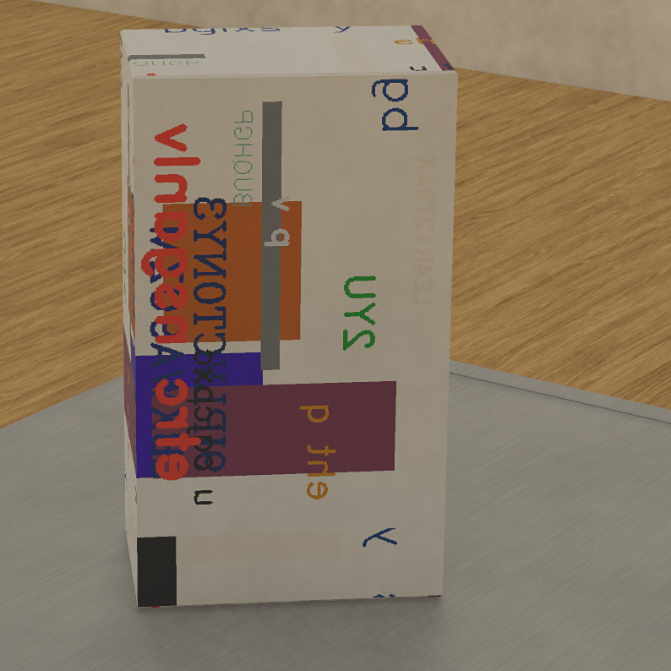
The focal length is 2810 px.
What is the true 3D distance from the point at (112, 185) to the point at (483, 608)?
roughly 2.831 m
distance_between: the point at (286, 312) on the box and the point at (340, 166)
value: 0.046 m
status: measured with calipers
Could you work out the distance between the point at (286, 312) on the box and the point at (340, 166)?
0.046 m
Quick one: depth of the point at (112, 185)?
roughly 3.637 m
